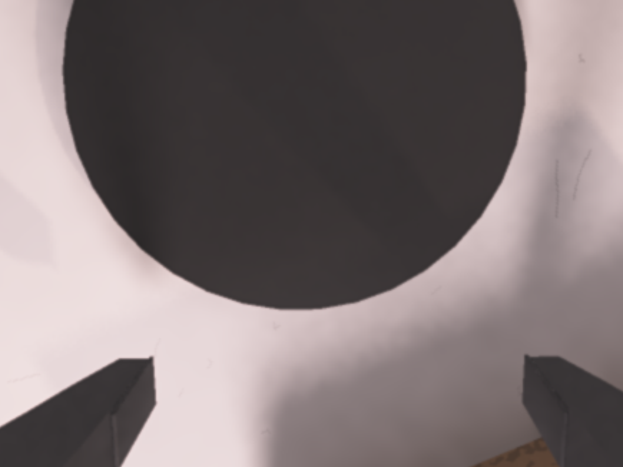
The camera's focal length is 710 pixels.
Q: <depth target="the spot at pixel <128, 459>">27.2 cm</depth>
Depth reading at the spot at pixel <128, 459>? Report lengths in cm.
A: 27.2 cm.
